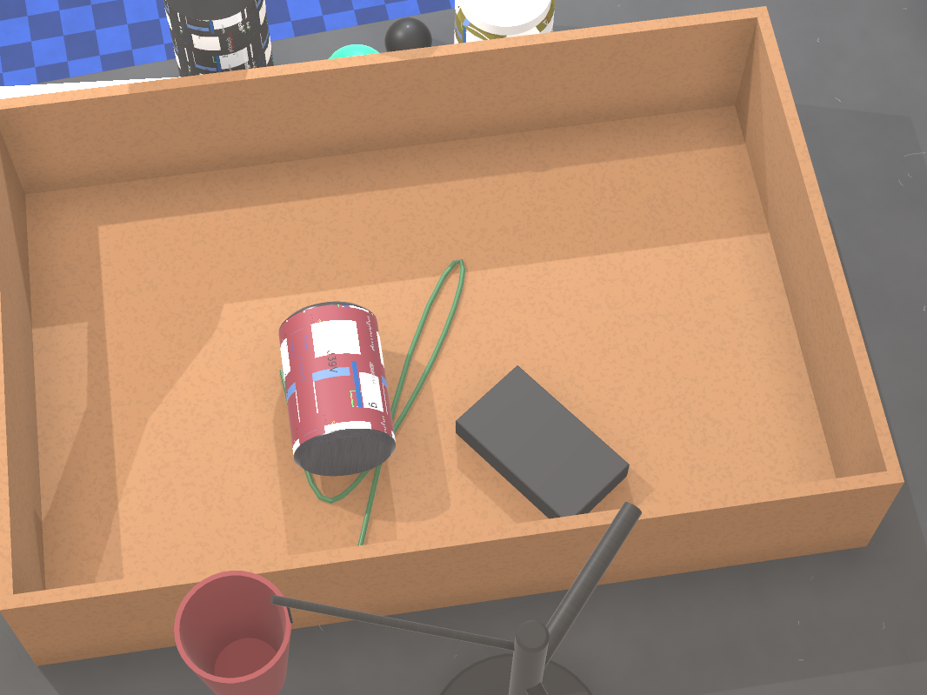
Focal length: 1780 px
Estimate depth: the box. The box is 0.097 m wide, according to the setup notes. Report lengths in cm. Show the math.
Actual size ≈ 9.7 cm (from the question)
Edge pixels: (510, 482), (572, 414)
Size in the image = √((572 - 510)² + (482 - 414)²) = 92 px
Distance = focal length × actual size / size in the image = 1780 × 9.7 / 92 = 187.7 cm
